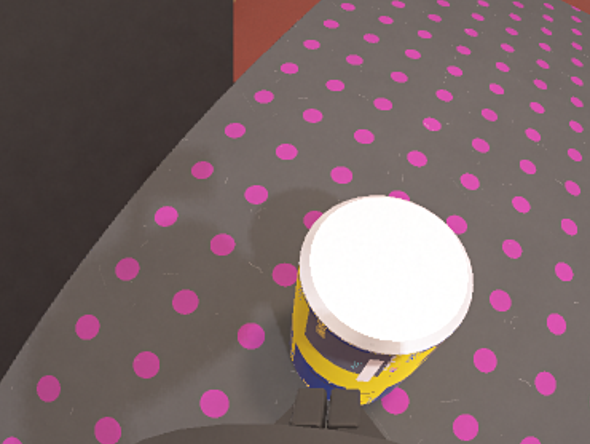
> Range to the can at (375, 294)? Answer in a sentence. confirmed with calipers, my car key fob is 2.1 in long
Its depth is about 6.8 in.
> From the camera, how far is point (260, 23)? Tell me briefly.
Maybe 67.4 in.
